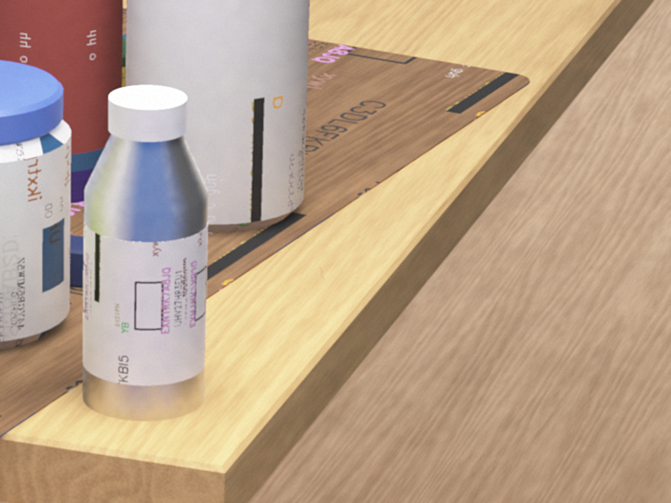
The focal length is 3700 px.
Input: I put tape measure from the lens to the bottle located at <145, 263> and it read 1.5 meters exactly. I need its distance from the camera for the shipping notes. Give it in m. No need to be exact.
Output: 1.5 meters.
